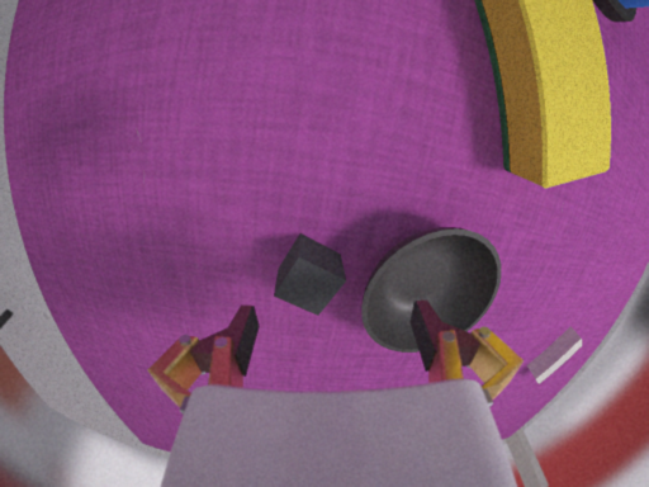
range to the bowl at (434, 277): 16.3 centimetres
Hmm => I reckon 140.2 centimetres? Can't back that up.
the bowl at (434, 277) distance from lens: 16.3 centimetres
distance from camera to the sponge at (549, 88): 7.9 centimetres
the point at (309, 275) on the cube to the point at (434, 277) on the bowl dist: 8.5 centimetres
